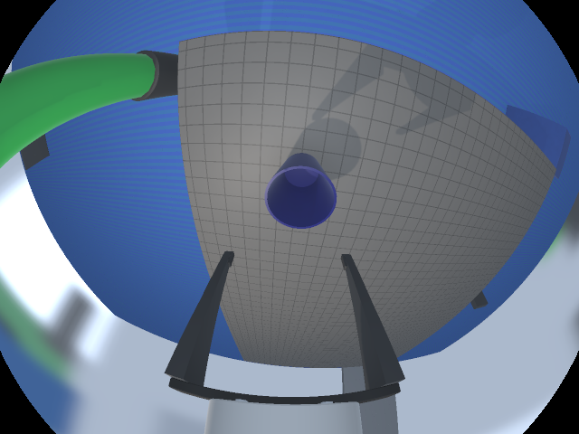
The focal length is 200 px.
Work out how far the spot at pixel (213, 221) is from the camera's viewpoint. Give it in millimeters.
approximately 377 mm
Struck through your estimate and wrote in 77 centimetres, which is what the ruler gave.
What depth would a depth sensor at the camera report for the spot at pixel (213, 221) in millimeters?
770 mm
